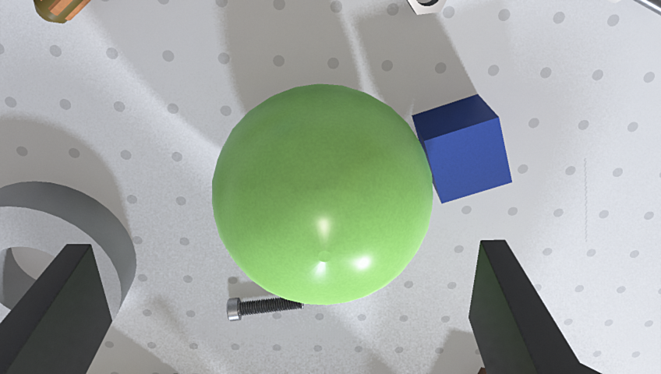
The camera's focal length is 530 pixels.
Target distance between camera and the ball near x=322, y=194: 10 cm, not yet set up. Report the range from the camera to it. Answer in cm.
about 13 cm
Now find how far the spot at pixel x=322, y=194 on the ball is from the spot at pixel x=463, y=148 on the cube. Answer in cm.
about 6 cm
